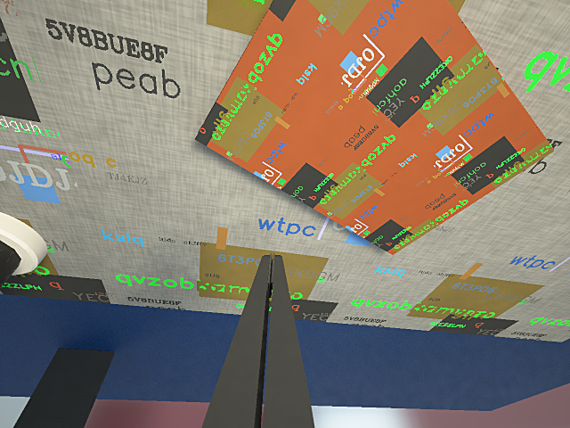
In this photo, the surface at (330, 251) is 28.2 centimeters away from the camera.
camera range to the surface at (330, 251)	28.2 centimeters.
